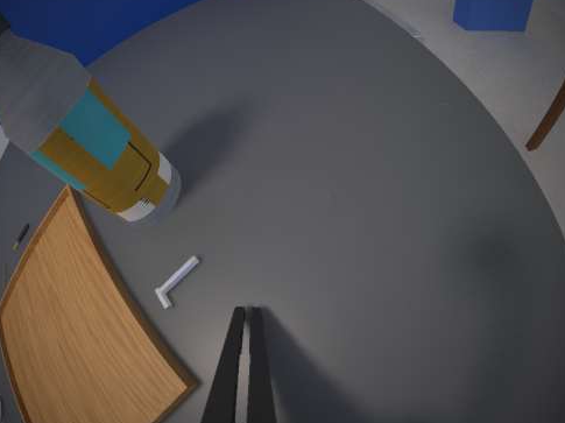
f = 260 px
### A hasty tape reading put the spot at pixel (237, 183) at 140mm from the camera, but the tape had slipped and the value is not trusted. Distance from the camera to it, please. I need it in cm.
I'd estimate 18.6 centimeters.

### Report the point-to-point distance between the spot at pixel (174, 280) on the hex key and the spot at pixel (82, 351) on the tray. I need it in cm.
I get 11.9 centimeters.

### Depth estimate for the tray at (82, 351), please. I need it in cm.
The camera is 15 centimeters from the tray at (82, 351).

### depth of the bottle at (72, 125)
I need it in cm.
About 9.9 centimeters.

